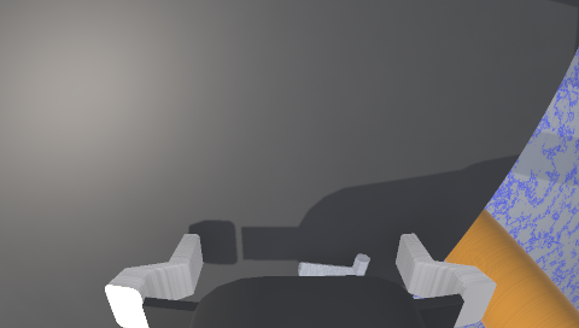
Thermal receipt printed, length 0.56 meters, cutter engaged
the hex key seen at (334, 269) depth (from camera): 0.17 meters
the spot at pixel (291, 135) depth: 0.15 meters
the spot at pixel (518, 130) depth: 0.15 meters
